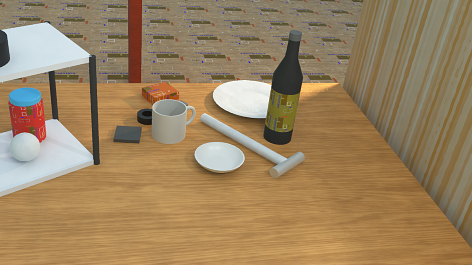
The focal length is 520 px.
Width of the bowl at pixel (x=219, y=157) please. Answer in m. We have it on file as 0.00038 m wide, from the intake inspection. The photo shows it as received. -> Roughly 0.12 m. The 0.00038 m figure must have the wrong number or unit.
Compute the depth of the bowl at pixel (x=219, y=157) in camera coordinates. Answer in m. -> Approx. 1.31 m
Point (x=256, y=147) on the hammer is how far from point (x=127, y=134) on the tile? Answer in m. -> Approx. 0.33 m
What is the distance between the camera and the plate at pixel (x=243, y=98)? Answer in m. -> Approx. 1.59 m
